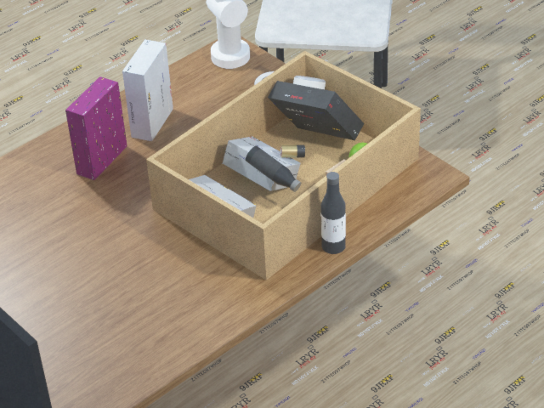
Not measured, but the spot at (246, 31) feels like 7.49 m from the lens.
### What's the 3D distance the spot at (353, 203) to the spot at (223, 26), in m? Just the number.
0.74

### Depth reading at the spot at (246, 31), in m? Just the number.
5.41

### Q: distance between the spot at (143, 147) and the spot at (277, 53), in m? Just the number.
1.39

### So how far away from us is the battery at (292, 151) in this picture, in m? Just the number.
3.59

